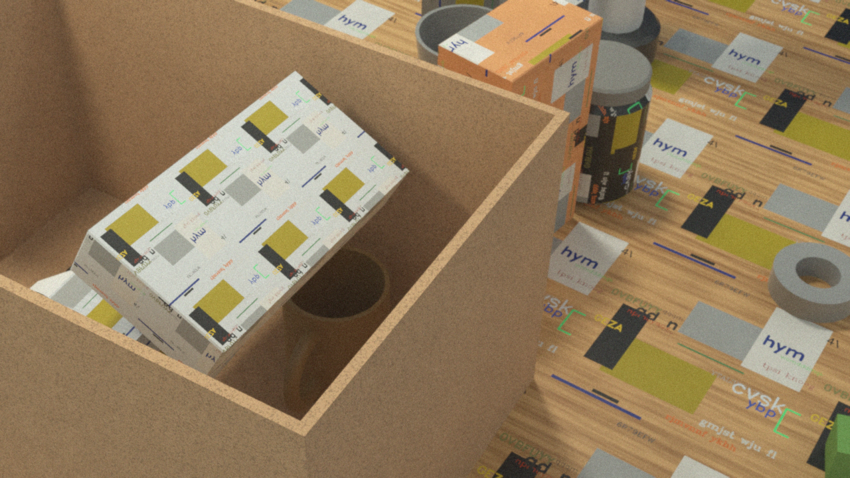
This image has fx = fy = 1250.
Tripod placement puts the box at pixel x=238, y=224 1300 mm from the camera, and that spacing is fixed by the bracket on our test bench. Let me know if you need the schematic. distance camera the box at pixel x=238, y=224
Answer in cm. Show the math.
Distance ≈ 130.0 cm, as given
No estimate is needed, so the answer is 130.0 cm.
